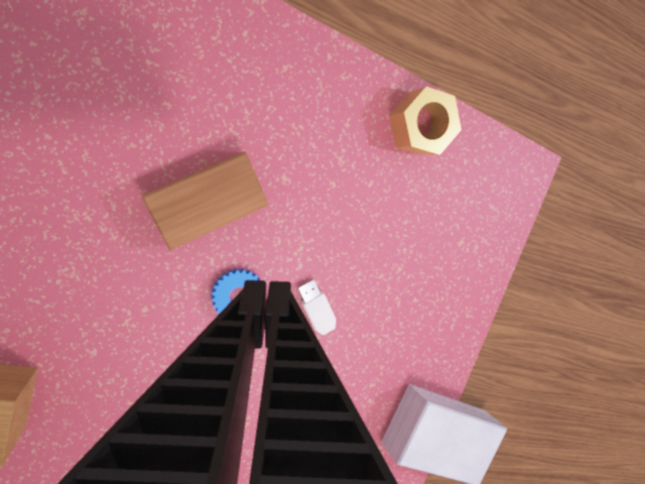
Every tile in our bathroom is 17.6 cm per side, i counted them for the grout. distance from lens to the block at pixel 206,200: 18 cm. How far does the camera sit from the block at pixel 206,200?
18 cm
